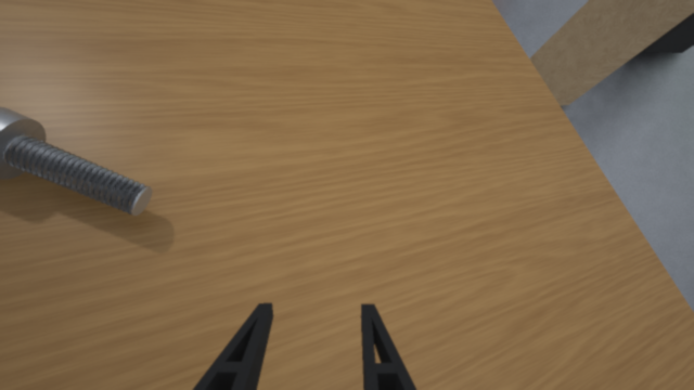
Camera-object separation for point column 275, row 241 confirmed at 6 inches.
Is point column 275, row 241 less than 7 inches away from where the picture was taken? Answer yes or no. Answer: Yes.
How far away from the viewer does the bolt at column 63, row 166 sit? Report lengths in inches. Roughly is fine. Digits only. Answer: 5
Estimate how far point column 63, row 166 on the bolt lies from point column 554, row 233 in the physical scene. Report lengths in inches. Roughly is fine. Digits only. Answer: 10
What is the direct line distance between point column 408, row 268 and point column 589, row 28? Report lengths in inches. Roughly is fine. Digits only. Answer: 50
